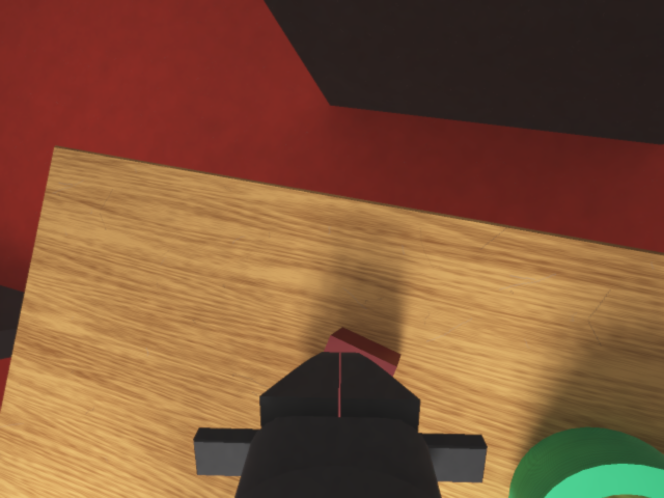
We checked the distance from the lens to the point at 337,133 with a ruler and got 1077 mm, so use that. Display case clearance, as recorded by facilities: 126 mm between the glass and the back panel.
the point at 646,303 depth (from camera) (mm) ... 240
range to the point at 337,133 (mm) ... 1077
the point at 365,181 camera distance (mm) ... 1053
